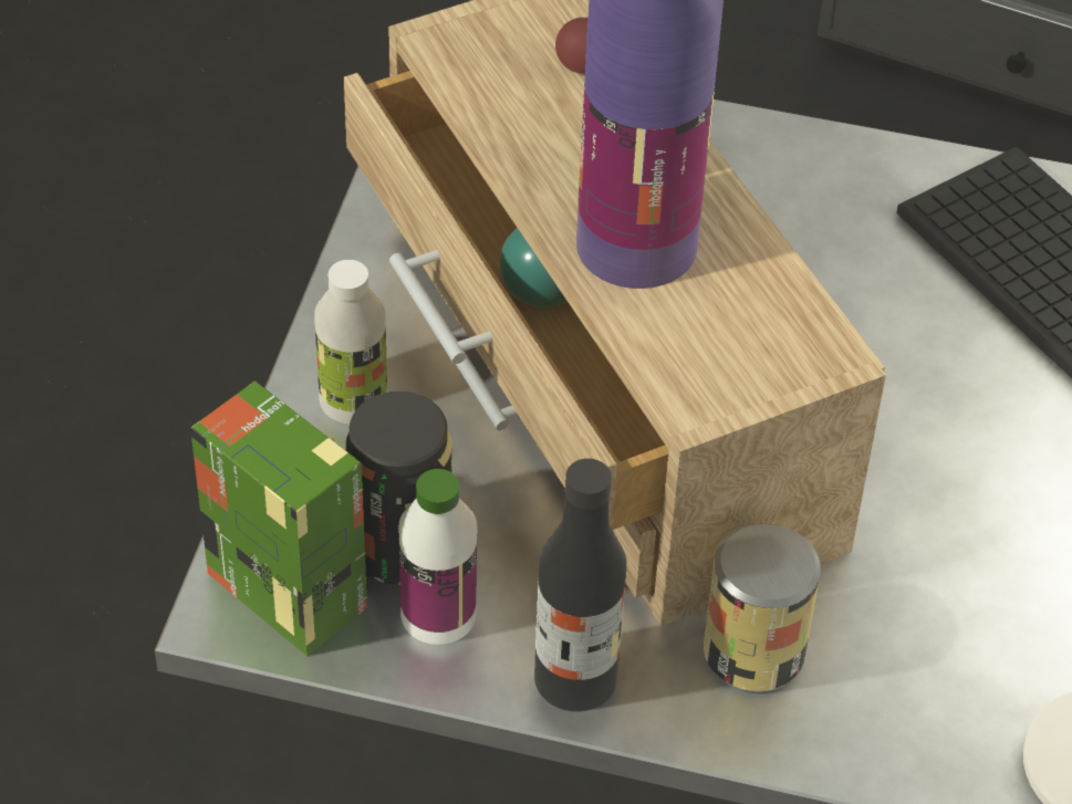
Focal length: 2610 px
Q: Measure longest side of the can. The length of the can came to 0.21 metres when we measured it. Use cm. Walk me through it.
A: Physical size ≈ 21.0 cm (from the question)
So the length is 21.0 cm.
